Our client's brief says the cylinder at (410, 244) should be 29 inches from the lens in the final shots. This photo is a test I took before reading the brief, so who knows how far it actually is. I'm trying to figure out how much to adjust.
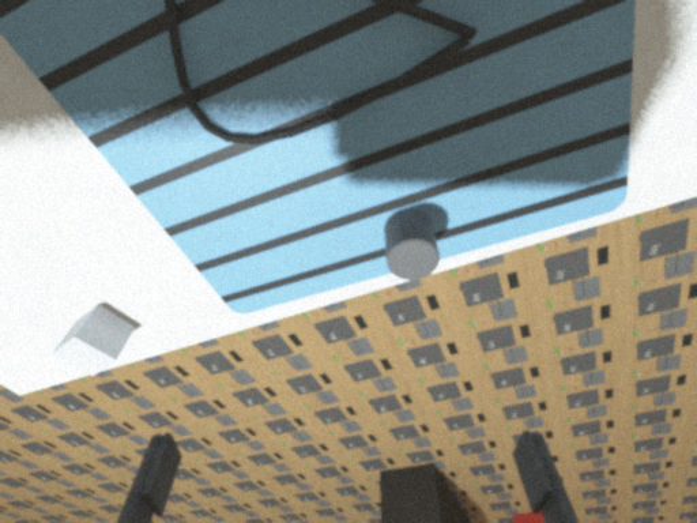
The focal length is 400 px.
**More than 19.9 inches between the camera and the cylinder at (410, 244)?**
No.

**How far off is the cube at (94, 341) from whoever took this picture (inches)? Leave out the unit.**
11.3

